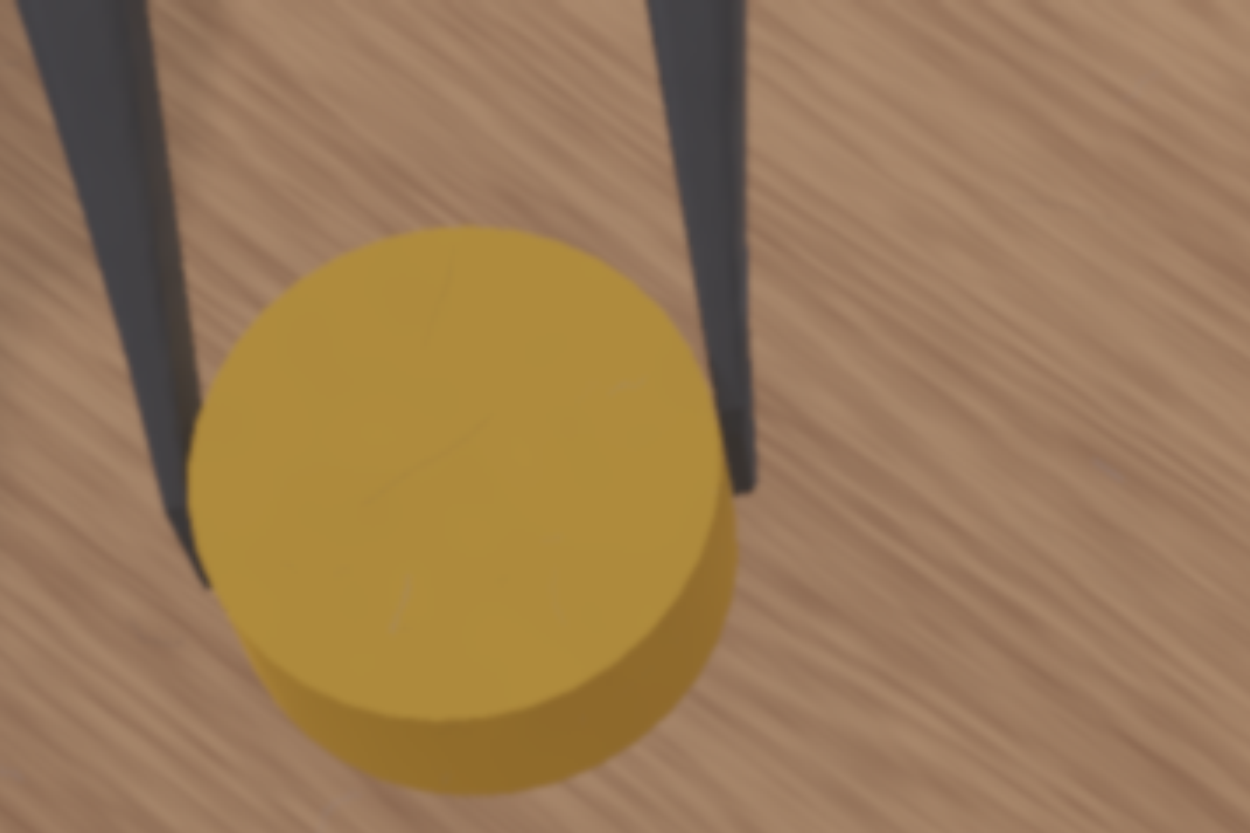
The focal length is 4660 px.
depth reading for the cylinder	40.1 cm
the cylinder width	4.5 cm
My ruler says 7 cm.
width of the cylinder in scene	7 cm
